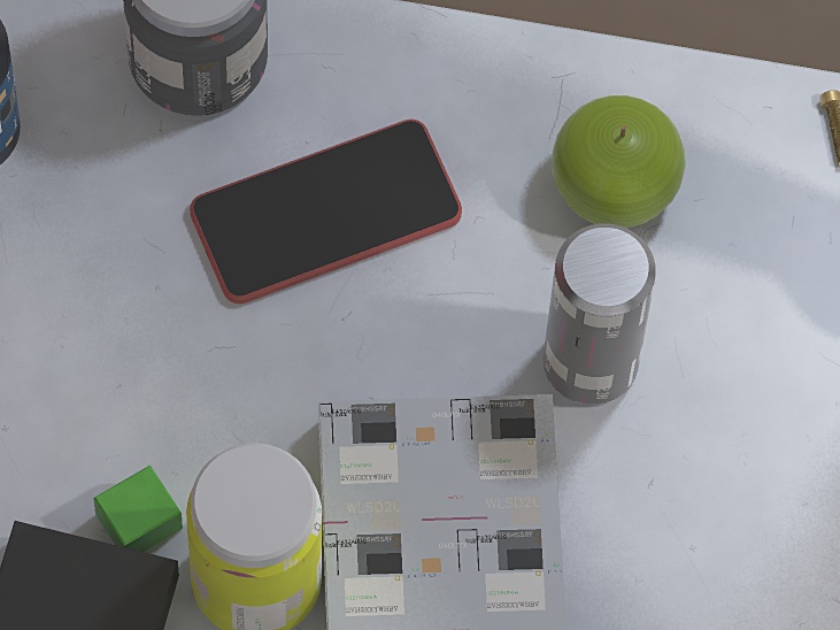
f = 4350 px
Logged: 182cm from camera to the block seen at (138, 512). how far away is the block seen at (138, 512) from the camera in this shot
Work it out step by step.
Depth ~ 182.0 cm, as given
No estimate is needed, so the answer is 182.0 cm.
